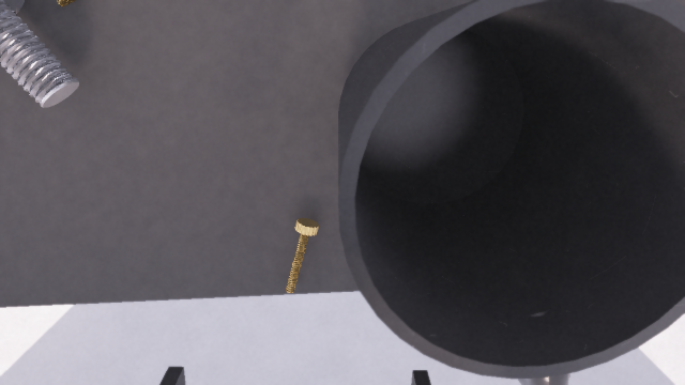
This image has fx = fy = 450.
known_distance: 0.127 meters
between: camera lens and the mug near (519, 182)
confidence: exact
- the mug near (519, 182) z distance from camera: 0.127 meters.
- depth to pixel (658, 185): 0.078 meters.
